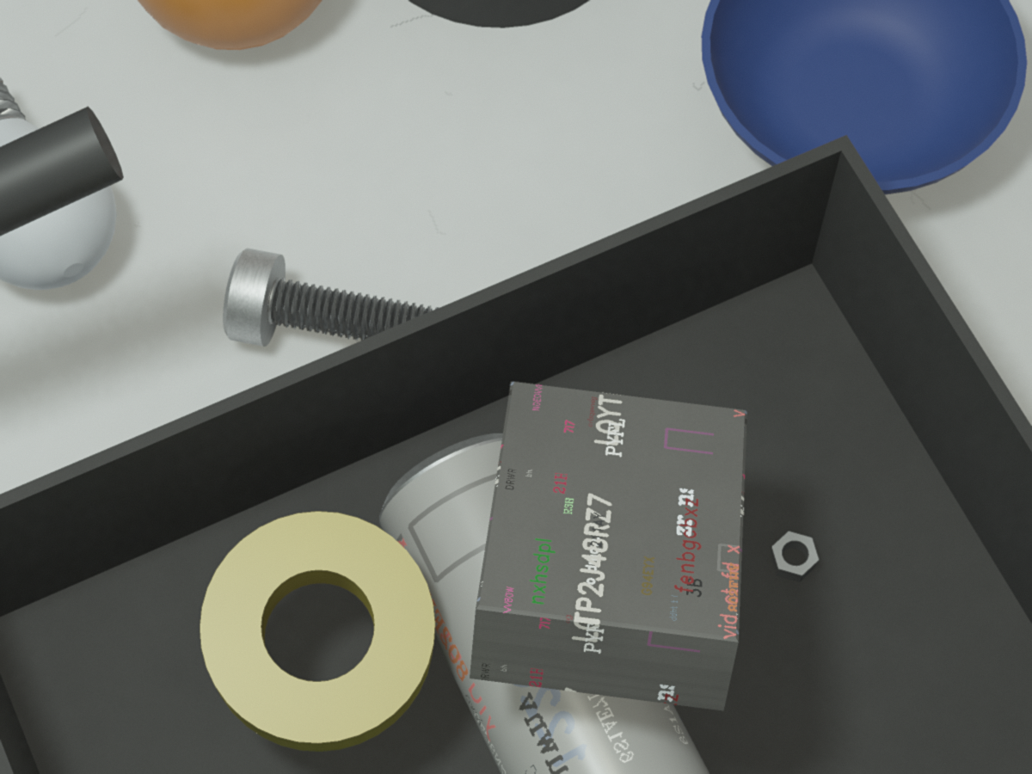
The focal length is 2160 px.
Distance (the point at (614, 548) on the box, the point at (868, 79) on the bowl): 9.9 in.
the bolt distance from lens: 27.2 in.
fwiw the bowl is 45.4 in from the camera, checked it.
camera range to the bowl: 45.4 in.
